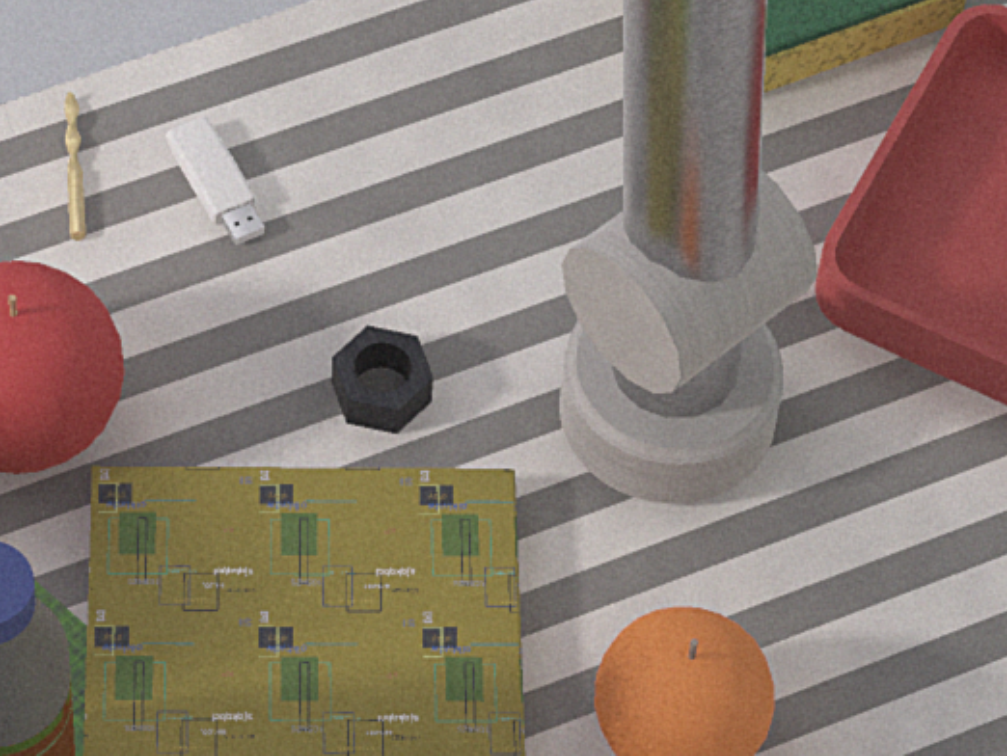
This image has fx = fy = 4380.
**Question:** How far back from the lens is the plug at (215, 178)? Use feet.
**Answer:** roughly 5.3 feet

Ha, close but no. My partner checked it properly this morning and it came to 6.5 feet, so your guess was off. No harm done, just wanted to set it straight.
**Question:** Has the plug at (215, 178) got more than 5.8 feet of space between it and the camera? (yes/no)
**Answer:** yes

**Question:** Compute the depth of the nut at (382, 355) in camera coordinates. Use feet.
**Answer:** roughly 6.3 feet

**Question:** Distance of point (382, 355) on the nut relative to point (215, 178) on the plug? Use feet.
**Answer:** roughly 0.4 feet

